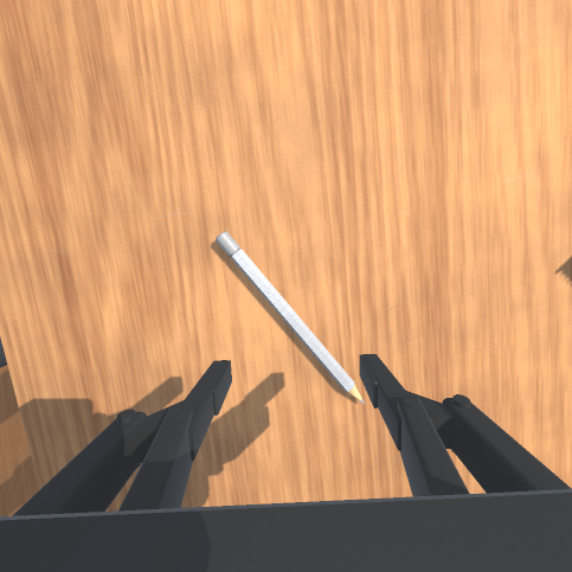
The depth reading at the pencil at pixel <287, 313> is 0.166 meters.
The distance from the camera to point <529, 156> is 0.151 meters.
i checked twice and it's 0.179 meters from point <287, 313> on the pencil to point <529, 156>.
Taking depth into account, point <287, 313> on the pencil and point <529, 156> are 0.179 meters apart.
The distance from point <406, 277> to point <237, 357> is 0.122 meters.
